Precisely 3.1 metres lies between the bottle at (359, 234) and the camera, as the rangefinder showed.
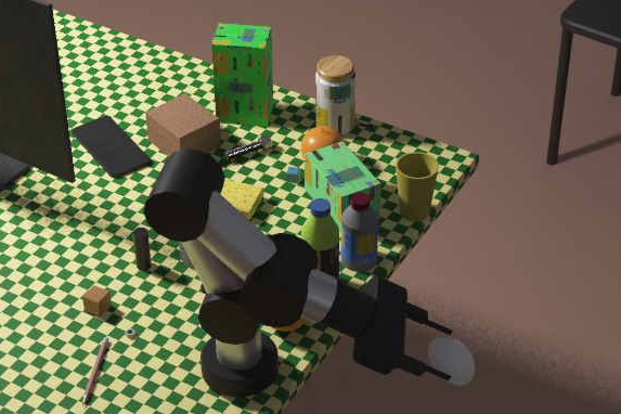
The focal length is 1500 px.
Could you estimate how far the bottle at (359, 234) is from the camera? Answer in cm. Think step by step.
Depth = 310.0 cm (from the question)
No estimate is needed, so the answer is 310.0 cm.
